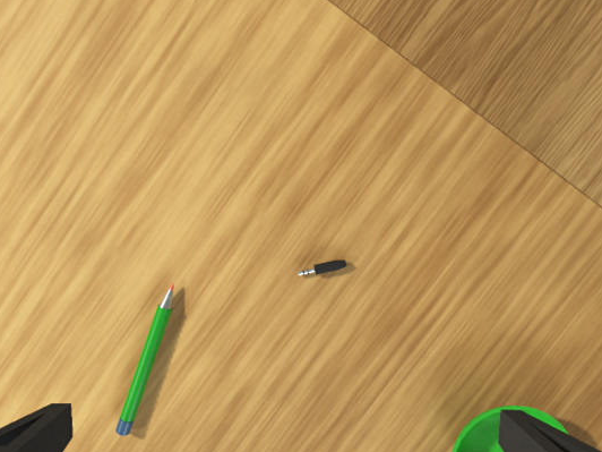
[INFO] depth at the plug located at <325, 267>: 37.4 centimeters.
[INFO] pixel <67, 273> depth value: 37.4 centimeters.
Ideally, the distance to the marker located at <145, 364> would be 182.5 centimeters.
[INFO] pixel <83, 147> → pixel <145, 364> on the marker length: 18 centimeters.
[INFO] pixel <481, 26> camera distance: 109.9 centimeters.
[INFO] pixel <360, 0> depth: 108.2 centimeters.
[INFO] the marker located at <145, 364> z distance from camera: 37.2 centimeters.
